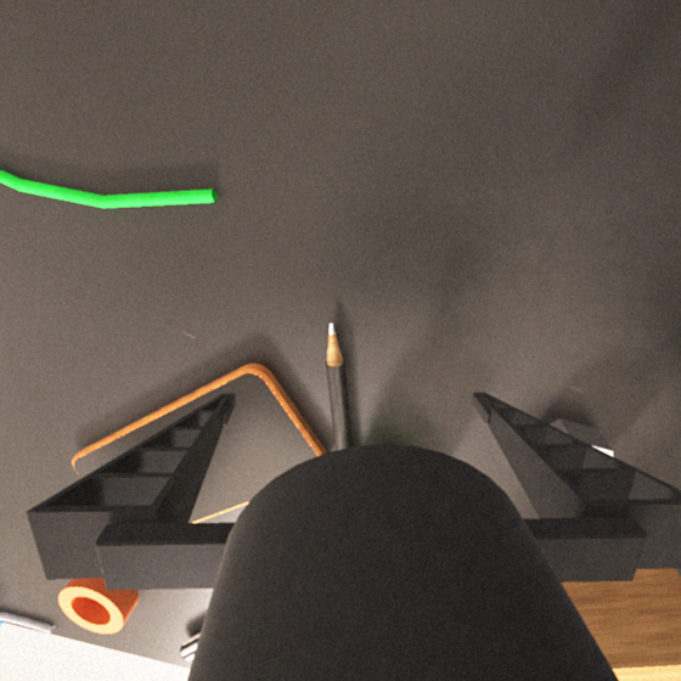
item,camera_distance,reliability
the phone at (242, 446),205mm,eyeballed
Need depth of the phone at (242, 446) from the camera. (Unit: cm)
Roughly 23.3 centimeters
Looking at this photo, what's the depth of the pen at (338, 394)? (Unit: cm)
Roughly 20.7 centimeters
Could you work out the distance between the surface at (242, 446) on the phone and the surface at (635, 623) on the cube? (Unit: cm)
Roughly 20.6 centimeters
